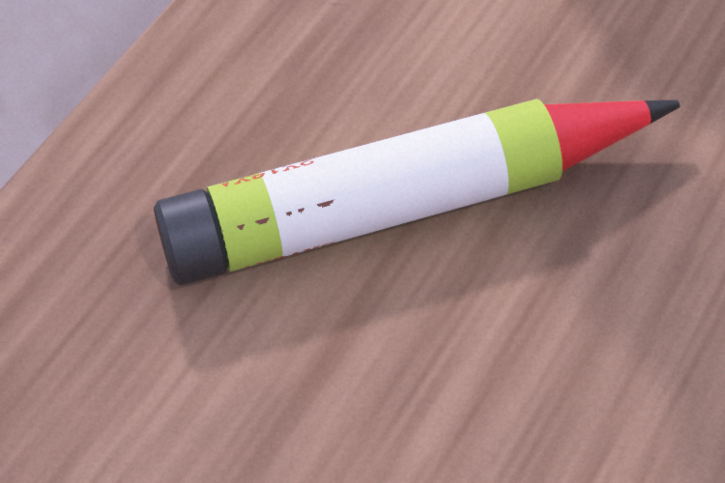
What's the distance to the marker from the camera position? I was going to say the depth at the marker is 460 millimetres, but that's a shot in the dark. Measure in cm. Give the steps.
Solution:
True size ~ 9.9 cm
Edge pixels: (162, 244), (678, 104)
Size in pixels = sqrt((678 - 162)**2 + (244 - 104)**2) = 535 px
Focal length ~ 1790 px
Depth = focal length * true size / size in pixels = 1790 * 9.9 / 535 = 33.1 cm
